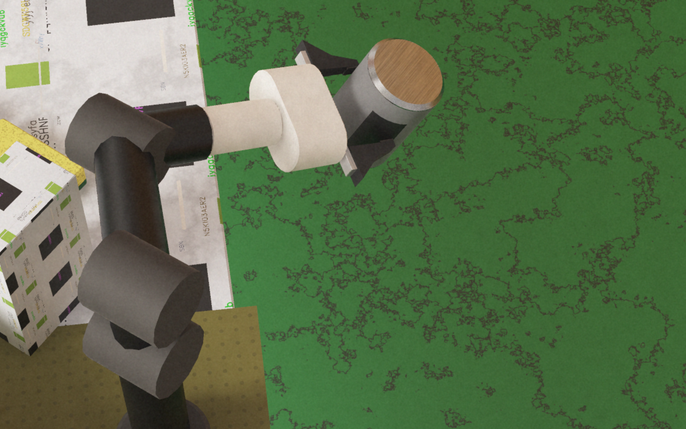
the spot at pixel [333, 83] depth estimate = 2444 millimeters
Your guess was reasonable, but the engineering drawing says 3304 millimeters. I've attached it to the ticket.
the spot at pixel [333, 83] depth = 3304 millimeters
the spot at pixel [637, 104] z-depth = 3279 millimeters
